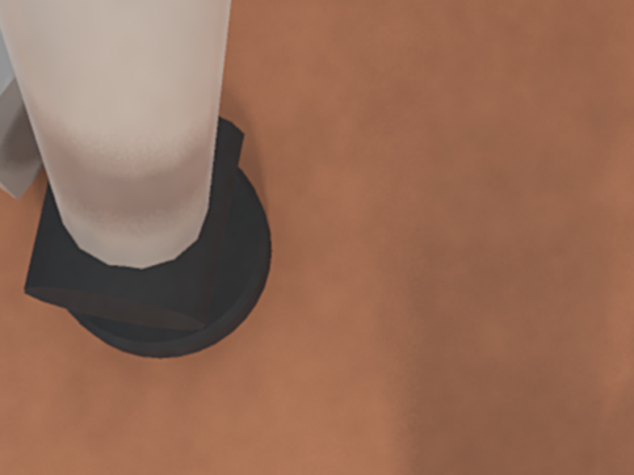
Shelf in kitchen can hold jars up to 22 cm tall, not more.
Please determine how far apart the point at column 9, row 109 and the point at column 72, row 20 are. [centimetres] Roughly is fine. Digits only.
44
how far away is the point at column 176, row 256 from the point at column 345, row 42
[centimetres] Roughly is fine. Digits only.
21
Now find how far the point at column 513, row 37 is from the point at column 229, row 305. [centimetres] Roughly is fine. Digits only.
22
